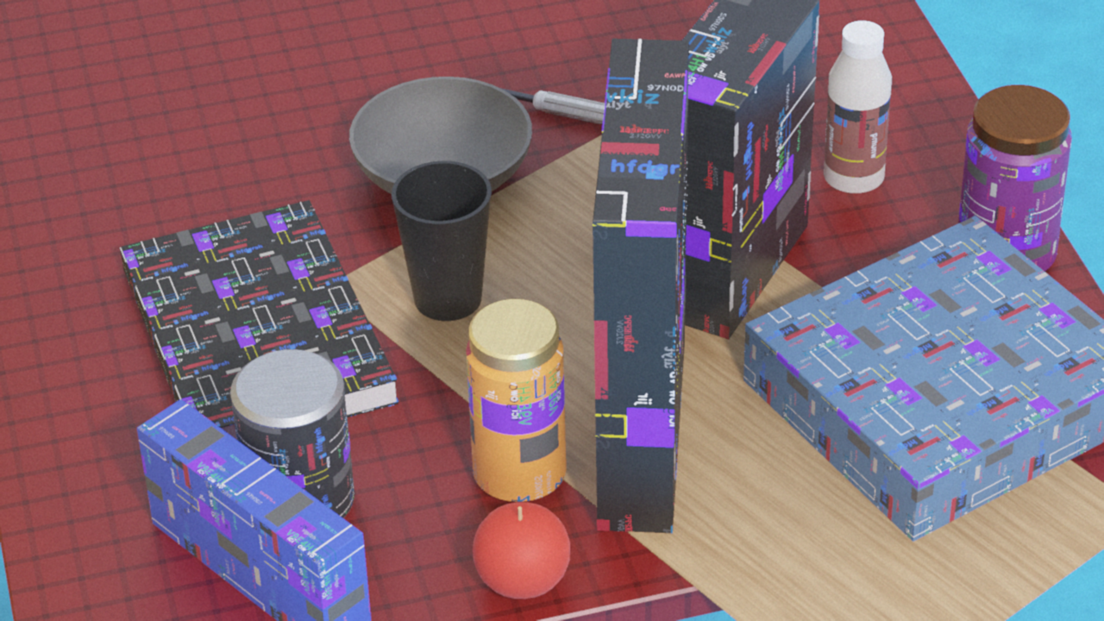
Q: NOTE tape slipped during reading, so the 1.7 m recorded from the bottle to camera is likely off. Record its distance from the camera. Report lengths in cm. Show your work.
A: True size ≈ 4.6 cm
Edge pixels: (827, 105), (888, 108)
Apparent size = sqrt((888 - 827)^2 + (108 - 105)^2) = 61 px
Focal length ≈ 2770 px
Distance = focal length * true size / apparent size = 2770 * 4.6 / 61 = 208.9 cm
